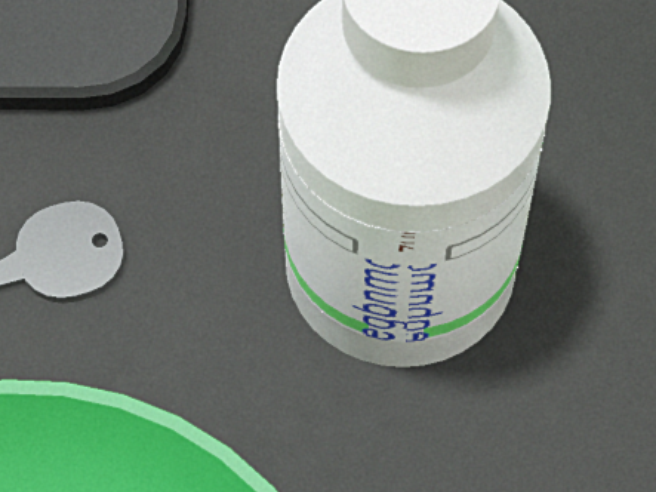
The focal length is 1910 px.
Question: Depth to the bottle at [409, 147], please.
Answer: 37.3 cm

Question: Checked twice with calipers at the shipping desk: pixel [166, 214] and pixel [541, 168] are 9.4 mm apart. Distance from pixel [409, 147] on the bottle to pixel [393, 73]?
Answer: 1.8 cm

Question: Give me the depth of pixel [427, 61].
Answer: 35.6 cm

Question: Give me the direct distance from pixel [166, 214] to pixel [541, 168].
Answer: It looks closer to 9.4 cm, so I'd double-check that 9.4 mm.

